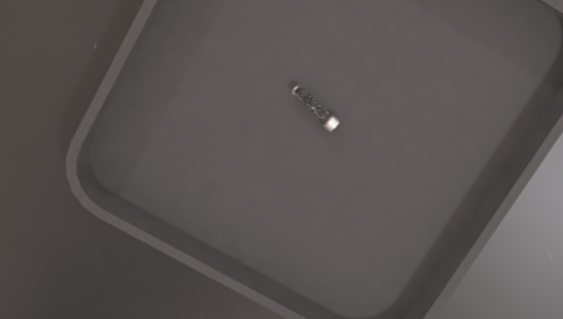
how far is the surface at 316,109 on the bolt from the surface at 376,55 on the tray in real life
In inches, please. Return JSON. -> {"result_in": 1.4}
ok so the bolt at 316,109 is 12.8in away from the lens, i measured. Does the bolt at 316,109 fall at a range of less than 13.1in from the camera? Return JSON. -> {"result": true}
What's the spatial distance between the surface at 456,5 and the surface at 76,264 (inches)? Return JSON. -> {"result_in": 8}
